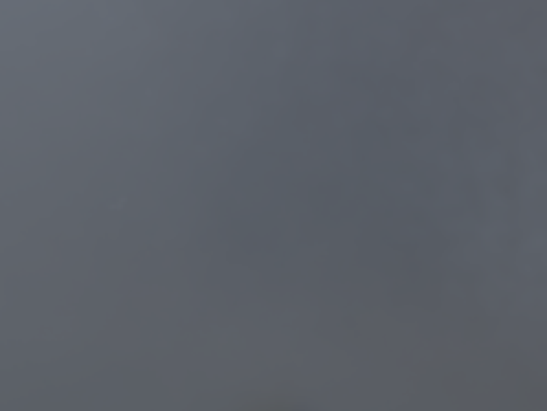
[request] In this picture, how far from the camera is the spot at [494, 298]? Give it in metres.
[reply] 0.177 m
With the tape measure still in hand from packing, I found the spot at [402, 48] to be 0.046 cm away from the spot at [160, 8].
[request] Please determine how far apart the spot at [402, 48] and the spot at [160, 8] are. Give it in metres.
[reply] About 0.046 m, going by the photo. Is 0.046 cm a typo?
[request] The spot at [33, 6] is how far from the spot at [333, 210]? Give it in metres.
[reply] 0.069 m
